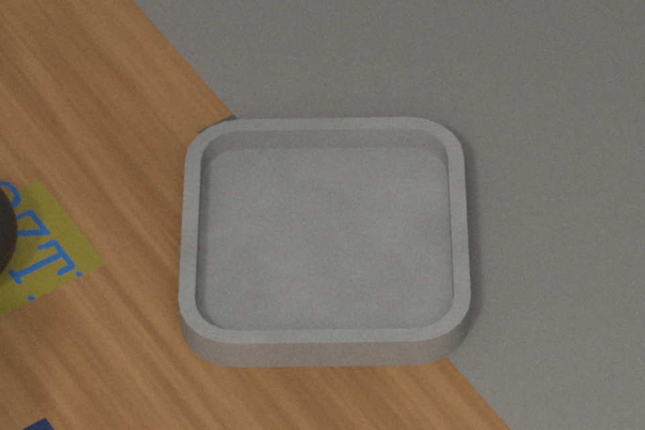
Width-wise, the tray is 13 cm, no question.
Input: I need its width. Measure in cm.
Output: 13
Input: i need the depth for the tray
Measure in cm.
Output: 115.7
